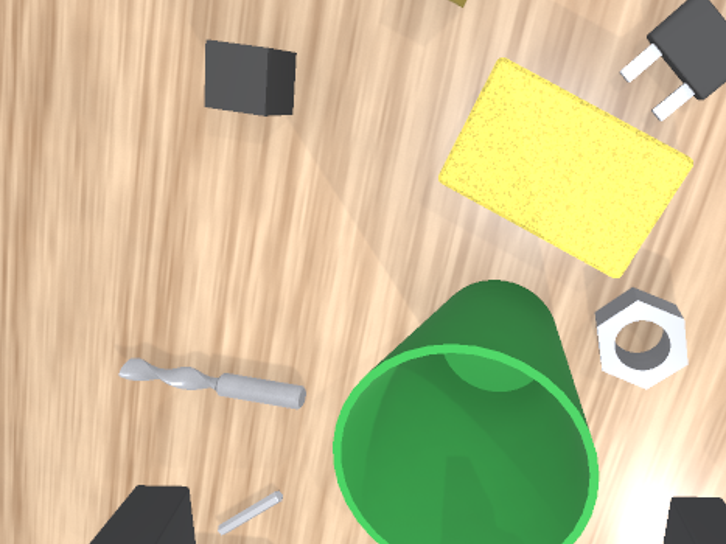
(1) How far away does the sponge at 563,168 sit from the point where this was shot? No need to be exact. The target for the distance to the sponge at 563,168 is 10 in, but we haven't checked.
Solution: Around 9 in.
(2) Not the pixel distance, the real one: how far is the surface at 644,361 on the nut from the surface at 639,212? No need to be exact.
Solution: Around 3 in.
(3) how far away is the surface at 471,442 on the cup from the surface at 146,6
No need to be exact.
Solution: Around 10 in.
